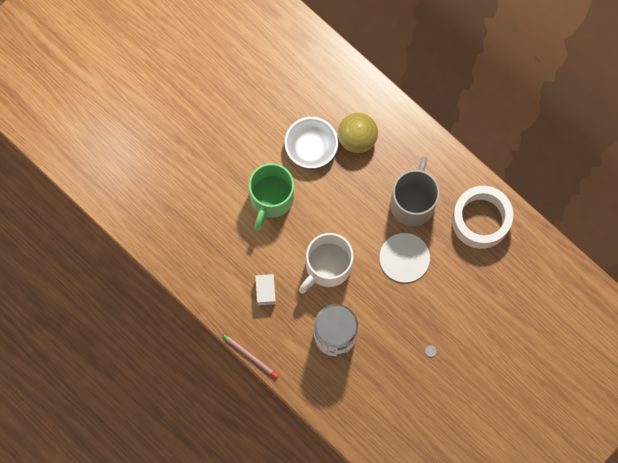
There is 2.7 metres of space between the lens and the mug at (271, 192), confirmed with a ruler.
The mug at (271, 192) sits 2.7 metres from the camera.
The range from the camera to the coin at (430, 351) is 2.64 metres.
